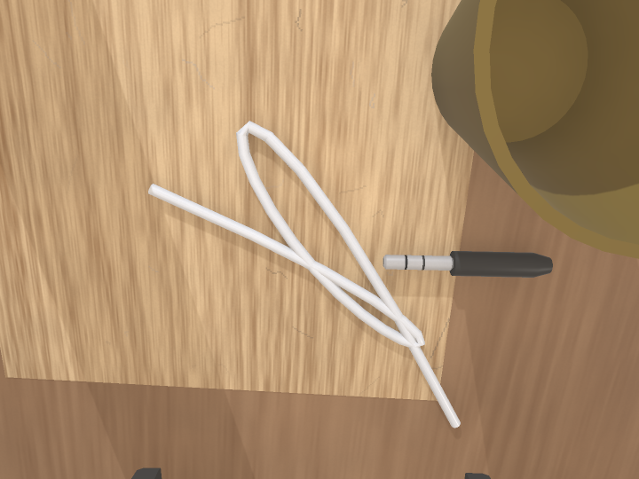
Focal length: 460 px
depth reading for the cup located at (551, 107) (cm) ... 18
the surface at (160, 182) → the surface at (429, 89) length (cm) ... 12
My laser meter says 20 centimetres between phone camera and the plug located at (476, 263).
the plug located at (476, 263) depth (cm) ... 20
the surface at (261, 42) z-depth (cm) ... 19
